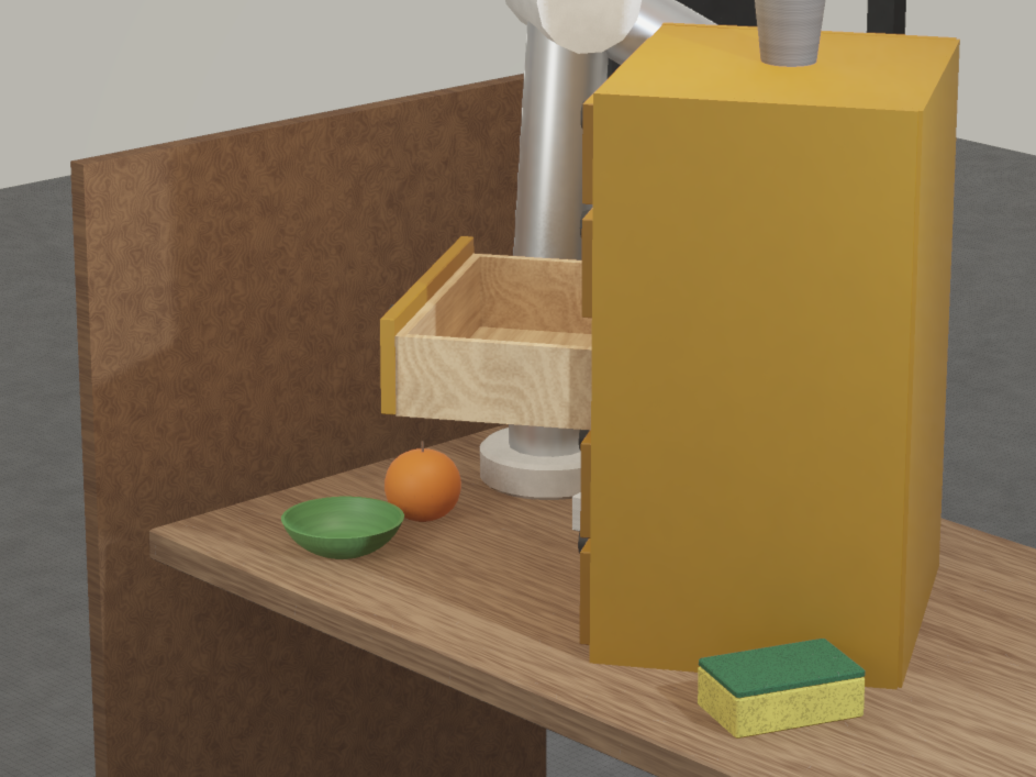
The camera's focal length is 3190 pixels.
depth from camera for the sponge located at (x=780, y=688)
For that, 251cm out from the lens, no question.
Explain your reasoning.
Depth = 251.0 cm, as given
No estimate is needed, so the answer is 251.0 cm.
